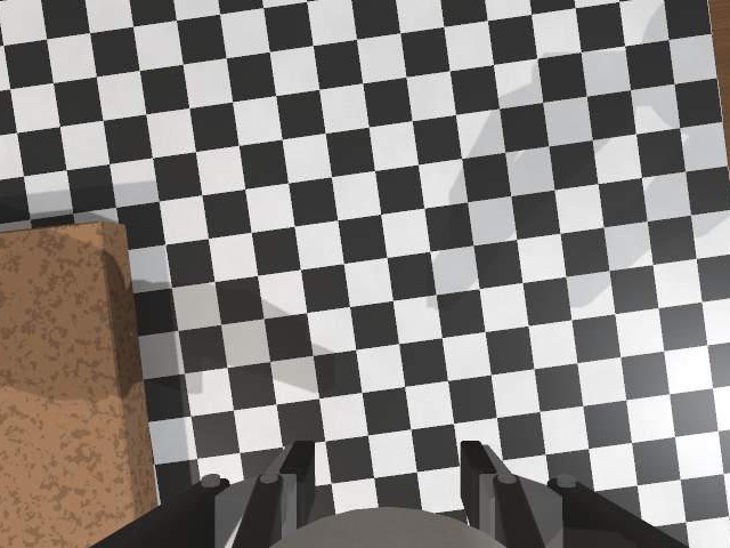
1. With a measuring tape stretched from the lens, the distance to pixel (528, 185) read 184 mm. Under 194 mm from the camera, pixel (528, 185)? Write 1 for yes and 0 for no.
1
